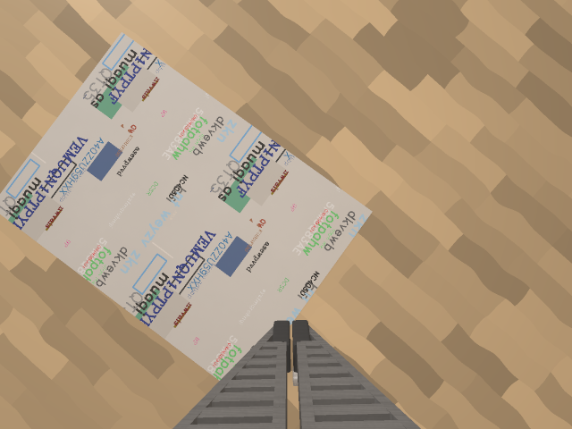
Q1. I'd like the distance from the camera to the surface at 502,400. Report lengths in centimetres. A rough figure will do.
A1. About 27 centimeters from the camera.

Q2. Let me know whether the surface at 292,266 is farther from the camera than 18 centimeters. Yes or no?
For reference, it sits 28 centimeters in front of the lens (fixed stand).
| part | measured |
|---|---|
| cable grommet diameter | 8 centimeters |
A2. Yes.

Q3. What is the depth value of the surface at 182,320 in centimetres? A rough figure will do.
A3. The depth is 28 centimeters.

